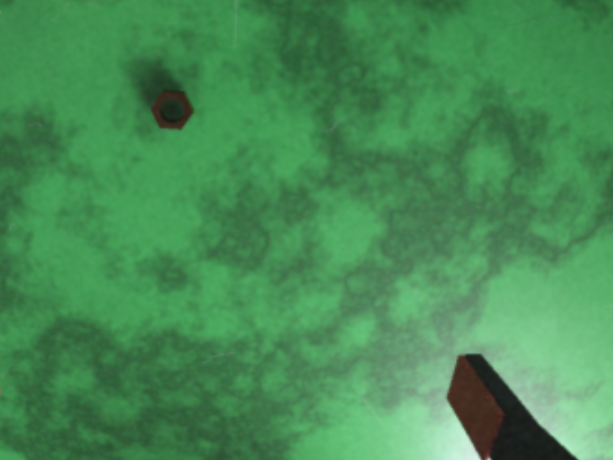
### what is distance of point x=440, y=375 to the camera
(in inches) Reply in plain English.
It's about 9.7 inches away.

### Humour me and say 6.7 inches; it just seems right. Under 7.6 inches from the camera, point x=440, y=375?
no

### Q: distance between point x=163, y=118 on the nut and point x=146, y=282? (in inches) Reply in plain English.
roughly 2.6 inches

